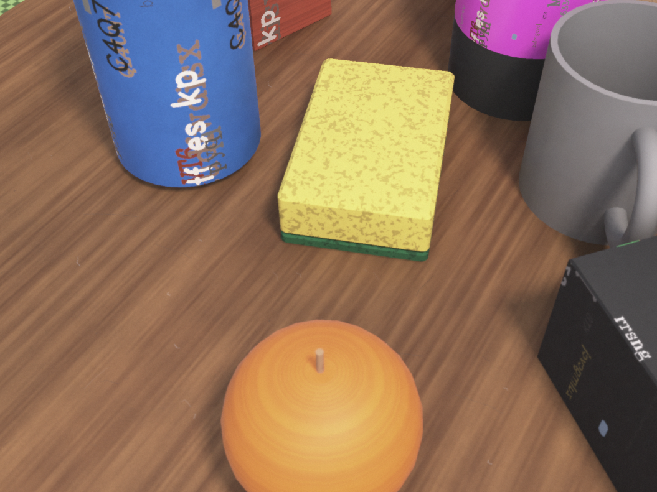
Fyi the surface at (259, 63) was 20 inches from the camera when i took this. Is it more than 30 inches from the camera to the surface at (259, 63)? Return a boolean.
False
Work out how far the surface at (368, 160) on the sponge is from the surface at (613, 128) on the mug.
5 inches
